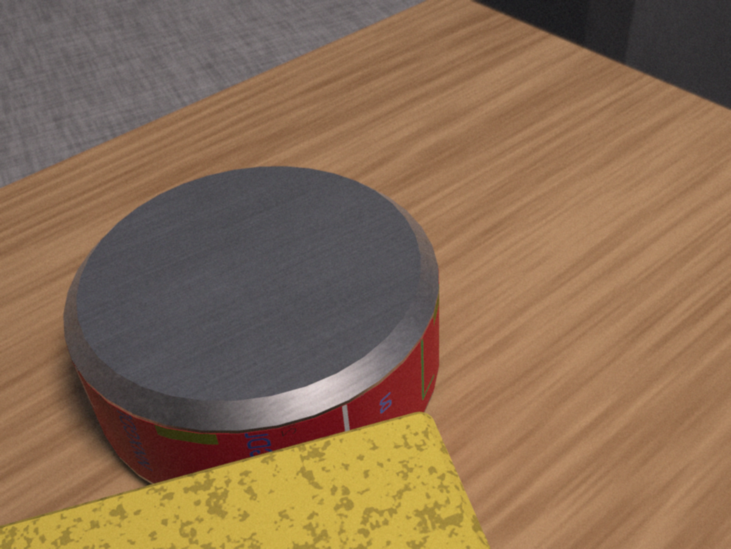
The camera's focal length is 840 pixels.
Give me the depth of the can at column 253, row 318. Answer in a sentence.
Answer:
It's 17.7 centimetres away.
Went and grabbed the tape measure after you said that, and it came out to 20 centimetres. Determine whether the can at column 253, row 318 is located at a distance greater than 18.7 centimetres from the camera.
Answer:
yes
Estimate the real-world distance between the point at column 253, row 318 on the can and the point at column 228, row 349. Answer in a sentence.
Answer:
I get 1.1 centimetres.
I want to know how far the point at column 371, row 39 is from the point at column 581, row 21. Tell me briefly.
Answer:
226.4 centimetres
